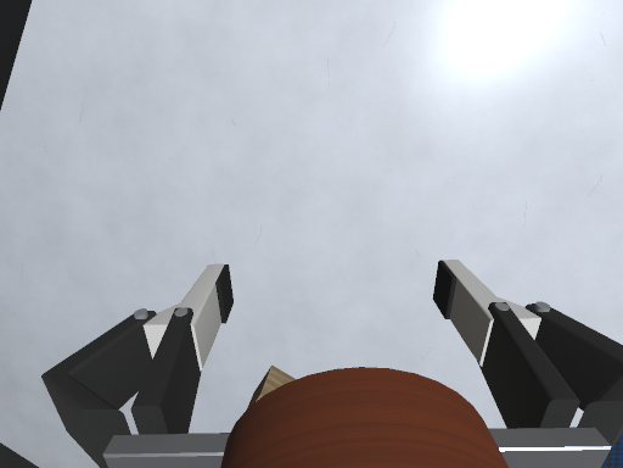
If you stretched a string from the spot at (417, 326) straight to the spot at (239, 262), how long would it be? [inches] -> 6.5
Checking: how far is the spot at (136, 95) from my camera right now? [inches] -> 10.2
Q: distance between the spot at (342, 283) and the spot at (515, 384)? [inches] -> 7.1
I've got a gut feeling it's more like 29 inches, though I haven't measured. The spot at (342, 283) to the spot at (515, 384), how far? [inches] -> 7.1
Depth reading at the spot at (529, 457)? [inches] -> 3.2
